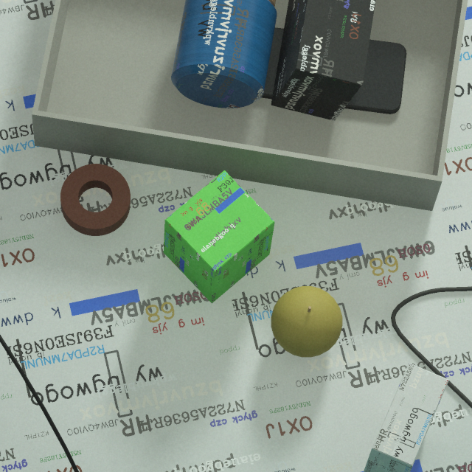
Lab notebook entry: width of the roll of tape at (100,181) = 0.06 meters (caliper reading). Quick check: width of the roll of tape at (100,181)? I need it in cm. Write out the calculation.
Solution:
Real size = 6.0 cm (given)
So the width is 6.0 cm.
